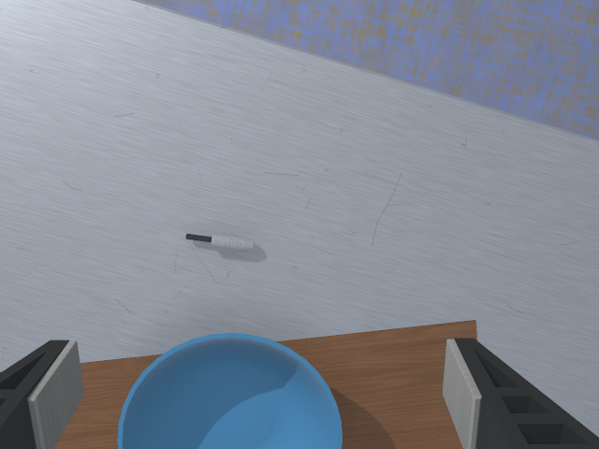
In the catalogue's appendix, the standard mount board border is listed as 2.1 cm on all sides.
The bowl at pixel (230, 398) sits 43.3 cm from the camera.
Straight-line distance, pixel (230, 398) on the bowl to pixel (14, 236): 18.9 cm.
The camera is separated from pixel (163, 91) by 40.6 cm.
